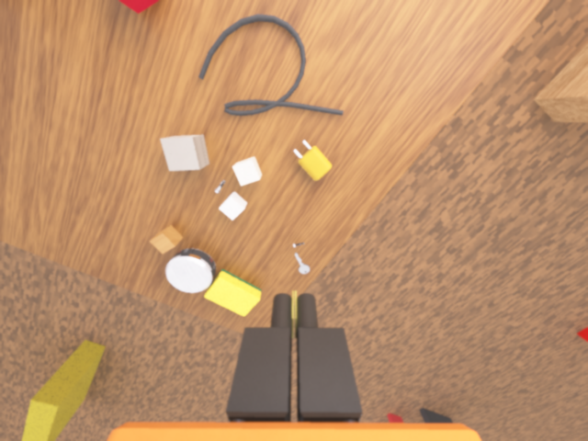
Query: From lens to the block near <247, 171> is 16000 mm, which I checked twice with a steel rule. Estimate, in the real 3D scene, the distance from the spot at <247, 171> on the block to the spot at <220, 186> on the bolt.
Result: They're about 66 mm apart.
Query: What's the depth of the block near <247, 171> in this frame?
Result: That 16000 mm doesn't fit this picture. I'd estimate 330 mm.
